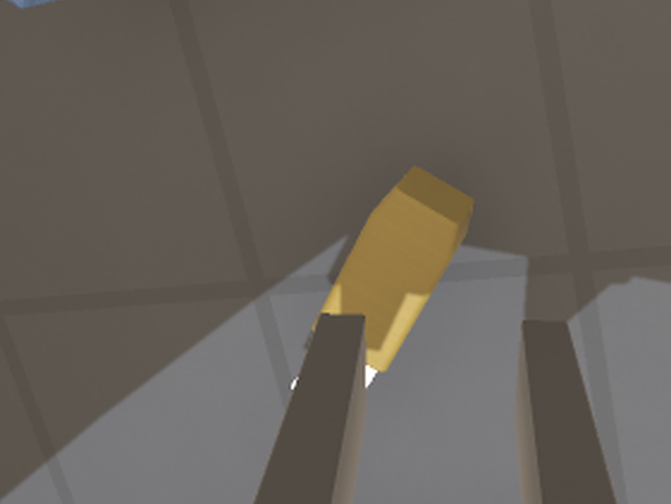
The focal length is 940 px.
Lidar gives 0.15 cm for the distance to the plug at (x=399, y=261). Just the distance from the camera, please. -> That 0.15 cm doesn't fit this picture. I'd estimate 0.147 m.
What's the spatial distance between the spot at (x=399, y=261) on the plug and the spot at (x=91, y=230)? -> ~0.067 m.
